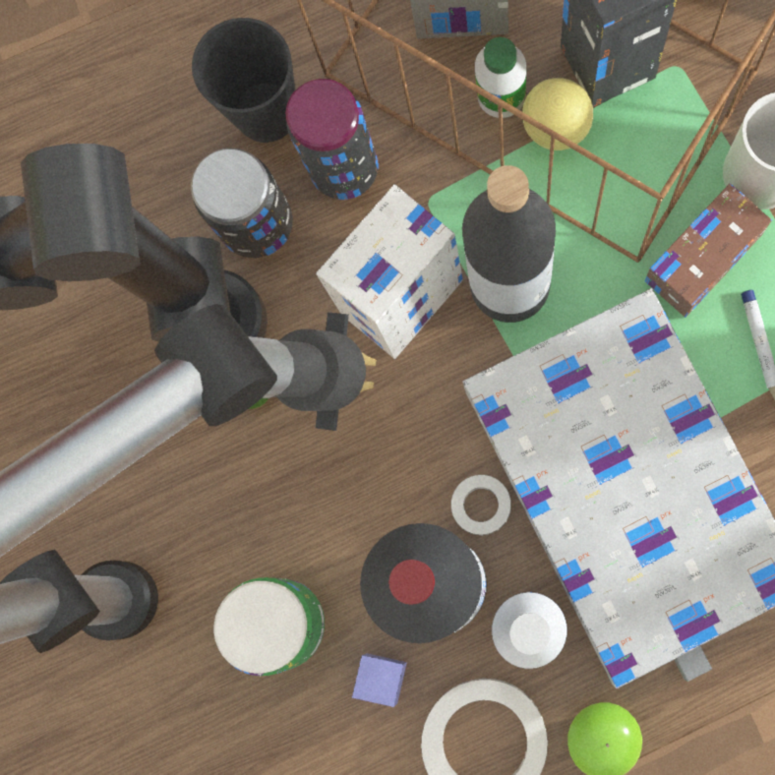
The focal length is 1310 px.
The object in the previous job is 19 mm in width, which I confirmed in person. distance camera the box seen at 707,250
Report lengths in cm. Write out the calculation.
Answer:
Real span ≈ 11.8 cm
Edge pixels: (663, 297), (751, 202)
Span in the image = sqrt((751 - 663)^2 + (297 - 202)^2) = 129 px
Distance = focal length * real span / span in the image = 1310 * 11.8 / 129 = 119.8 cm
